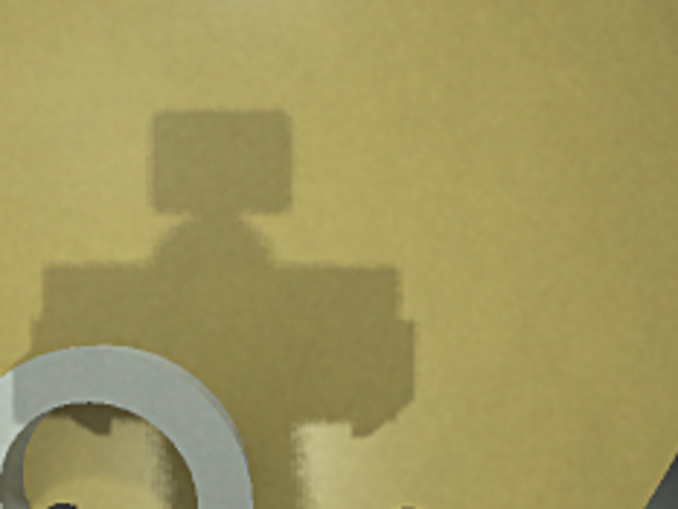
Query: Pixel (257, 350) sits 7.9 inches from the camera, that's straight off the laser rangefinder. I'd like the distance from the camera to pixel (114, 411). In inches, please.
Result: That's 7.3 inches.
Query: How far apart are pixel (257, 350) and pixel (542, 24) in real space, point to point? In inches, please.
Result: Straight line: 8.5 inches.
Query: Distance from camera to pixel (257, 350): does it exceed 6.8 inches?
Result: Yes
